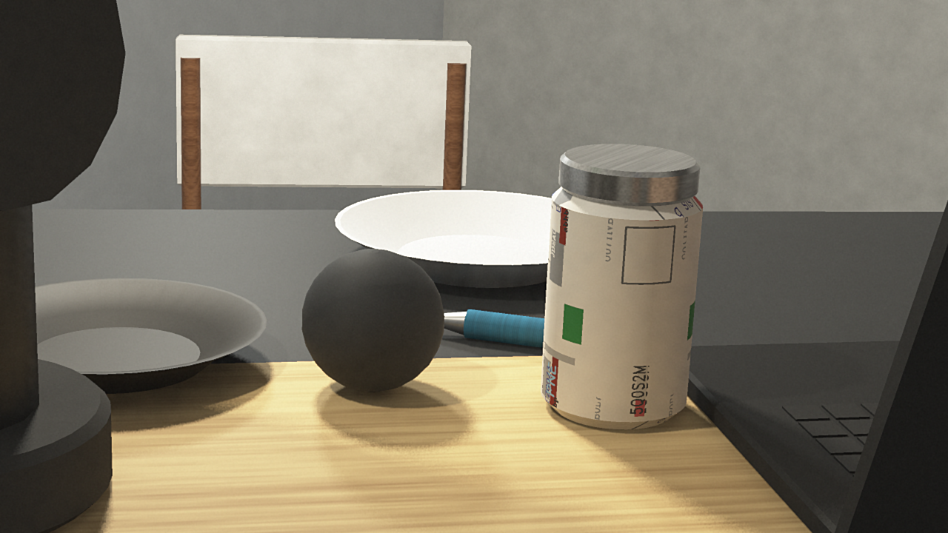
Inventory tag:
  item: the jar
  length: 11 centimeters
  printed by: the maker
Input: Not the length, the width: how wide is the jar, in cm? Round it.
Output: Approx. 6 centimeters
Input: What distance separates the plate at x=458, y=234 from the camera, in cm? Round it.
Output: Approx. 86 centimeters
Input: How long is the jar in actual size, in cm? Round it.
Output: 11 centimeters
